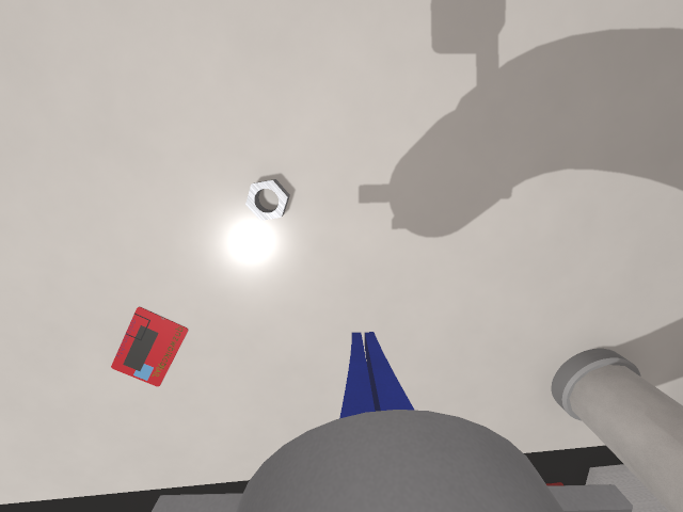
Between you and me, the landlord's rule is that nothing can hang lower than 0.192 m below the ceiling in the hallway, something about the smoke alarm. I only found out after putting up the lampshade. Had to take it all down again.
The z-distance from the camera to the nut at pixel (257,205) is 0.254 m.
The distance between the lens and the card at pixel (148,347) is 0.305 m.
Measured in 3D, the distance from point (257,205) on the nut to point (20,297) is 0.258 m.
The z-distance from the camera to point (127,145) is 0.245 m.
